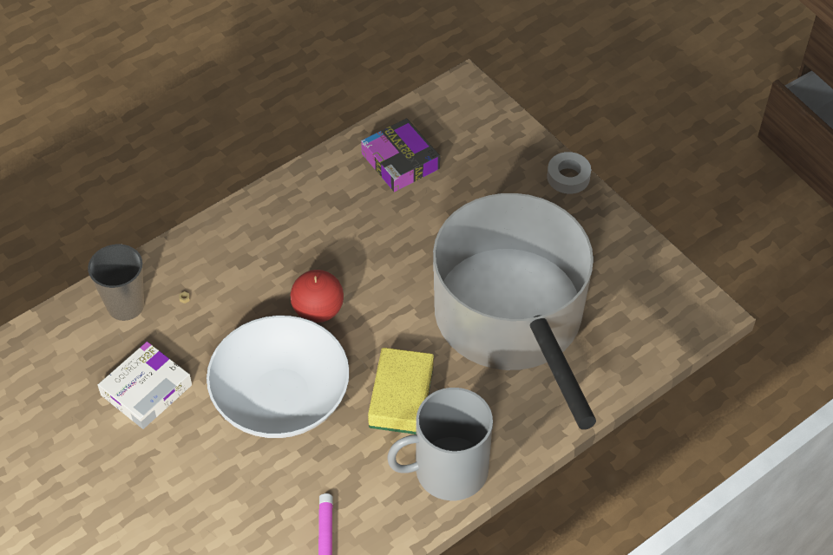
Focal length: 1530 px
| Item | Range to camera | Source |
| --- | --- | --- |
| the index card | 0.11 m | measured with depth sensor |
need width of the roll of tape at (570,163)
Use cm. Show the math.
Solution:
Distance ≈ 212.0 cm
Edge pixels: (547, 172), (590, 172)
Size in pixels = 590 − 547 = 43 px
True size = distance × size in pixels / focal length = 212.0 × 43 / 1530 = 6.0 cm
